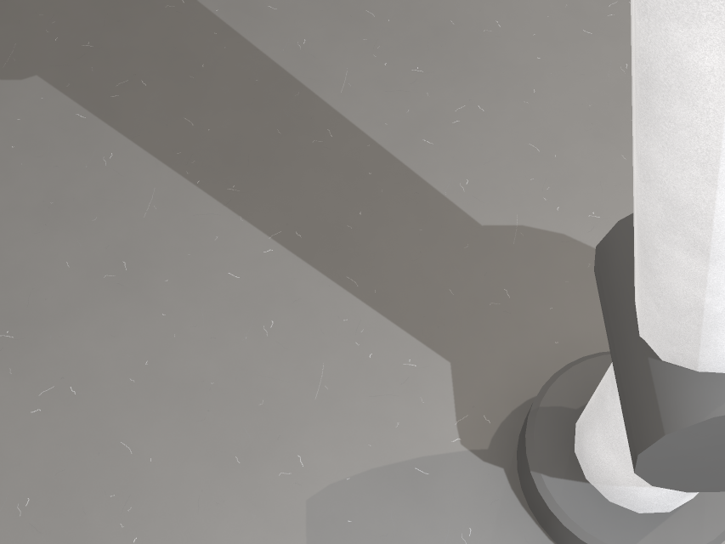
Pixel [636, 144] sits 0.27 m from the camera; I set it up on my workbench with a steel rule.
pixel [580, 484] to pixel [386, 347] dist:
0.124 m.
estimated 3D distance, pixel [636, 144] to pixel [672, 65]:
0.053 m.
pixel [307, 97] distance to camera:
0.606 m.
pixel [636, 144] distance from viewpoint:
0.27 m.
